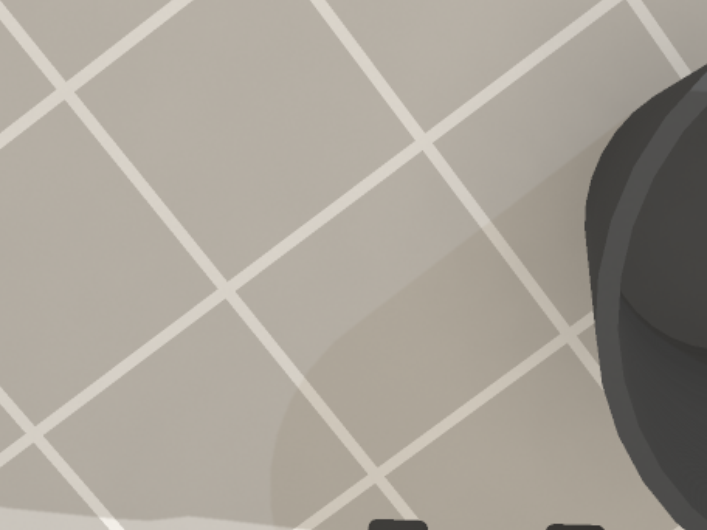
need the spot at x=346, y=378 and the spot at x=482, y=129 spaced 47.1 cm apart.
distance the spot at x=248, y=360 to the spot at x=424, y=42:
7.4 cm
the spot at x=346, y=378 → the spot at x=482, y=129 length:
5.9 cm
